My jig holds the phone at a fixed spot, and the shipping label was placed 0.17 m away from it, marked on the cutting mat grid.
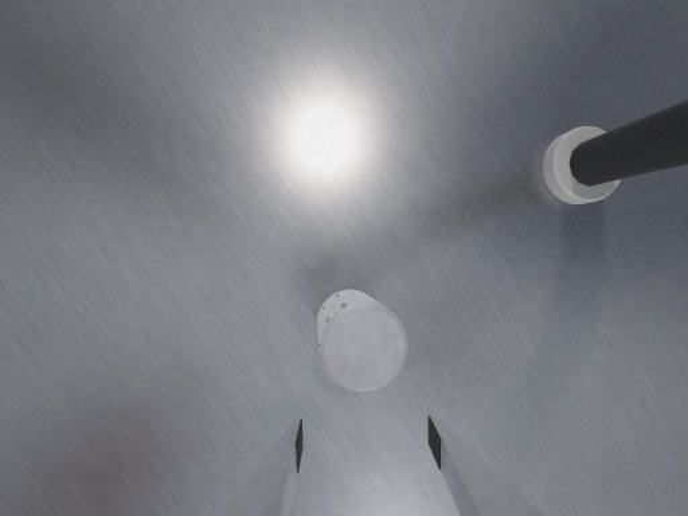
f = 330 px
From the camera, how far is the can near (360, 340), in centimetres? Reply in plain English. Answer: The distance between the lens and the can near (360, 340) is 26.5 centimeters.
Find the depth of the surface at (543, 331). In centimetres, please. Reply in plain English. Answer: The surface at (543, 331) is at a depth of 40 centimeters.
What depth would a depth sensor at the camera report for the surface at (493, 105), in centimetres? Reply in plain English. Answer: The depth of the surface at (493, 105) is 39.1 centimeters.
